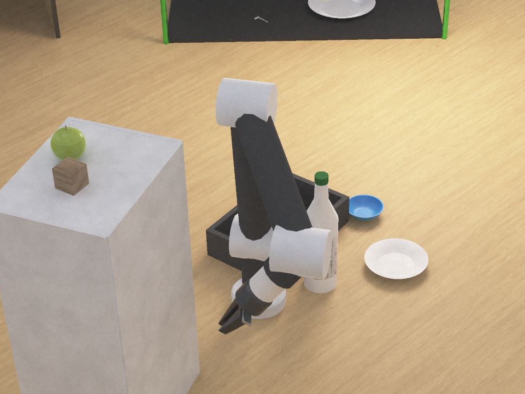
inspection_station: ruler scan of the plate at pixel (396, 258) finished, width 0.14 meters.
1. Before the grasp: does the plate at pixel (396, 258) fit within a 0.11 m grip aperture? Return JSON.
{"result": false}
